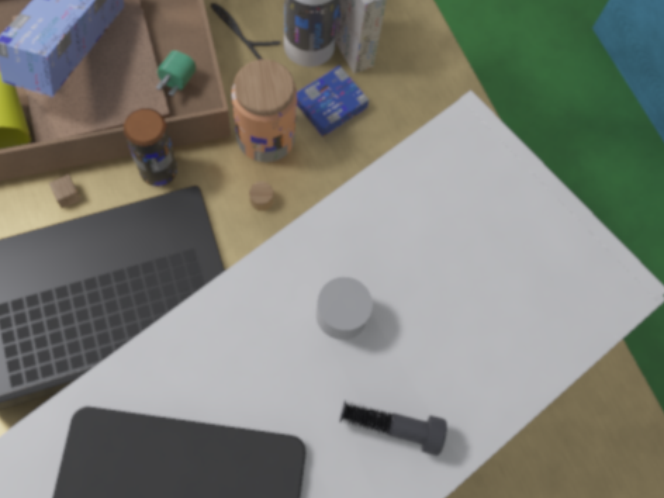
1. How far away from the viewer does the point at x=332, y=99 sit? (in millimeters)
roughly 1162 mm
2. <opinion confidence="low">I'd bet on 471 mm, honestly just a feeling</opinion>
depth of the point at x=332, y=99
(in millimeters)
roughly 1162 mm
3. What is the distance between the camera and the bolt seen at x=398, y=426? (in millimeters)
roughly 537 mm
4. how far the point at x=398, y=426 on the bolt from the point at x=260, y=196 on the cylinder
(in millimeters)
roughly 612 mm
